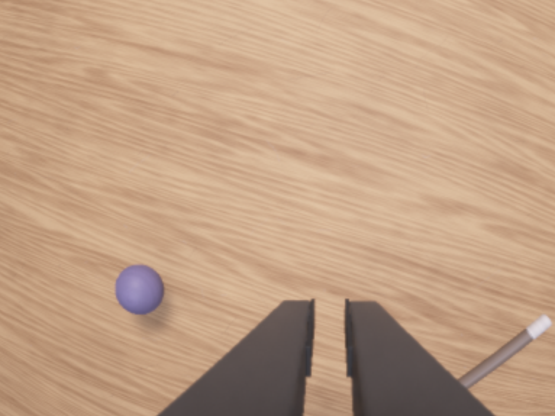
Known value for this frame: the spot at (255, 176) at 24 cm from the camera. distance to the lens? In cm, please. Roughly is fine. 24 cm
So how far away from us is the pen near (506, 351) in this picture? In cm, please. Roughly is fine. Roughly 24 cm
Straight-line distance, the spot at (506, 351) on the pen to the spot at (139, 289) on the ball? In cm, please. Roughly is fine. Roughly 23 cm
